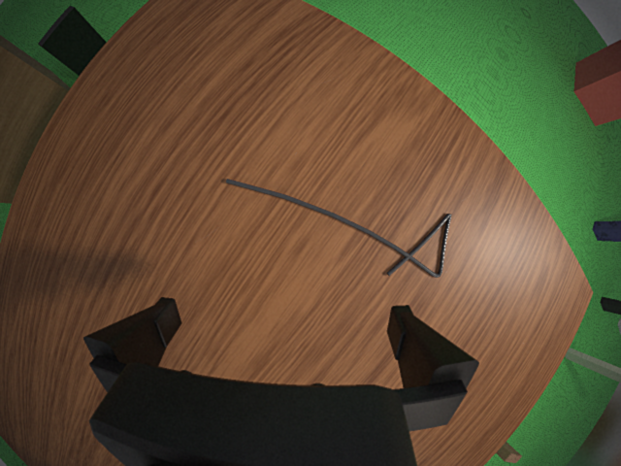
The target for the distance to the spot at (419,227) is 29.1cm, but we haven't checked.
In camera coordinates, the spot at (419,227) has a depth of 23cm.
